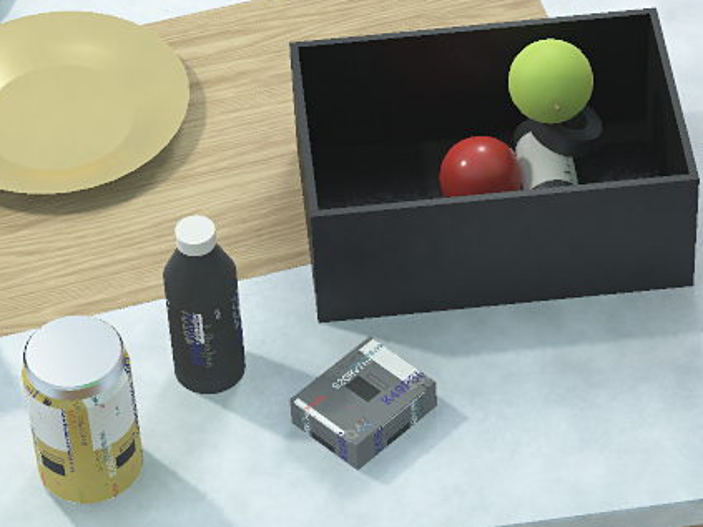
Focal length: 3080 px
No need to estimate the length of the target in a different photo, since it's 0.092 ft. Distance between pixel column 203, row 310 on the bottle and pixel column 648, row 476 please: 1.2 ft
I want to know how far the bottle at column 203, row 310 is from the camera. 7.6 ft
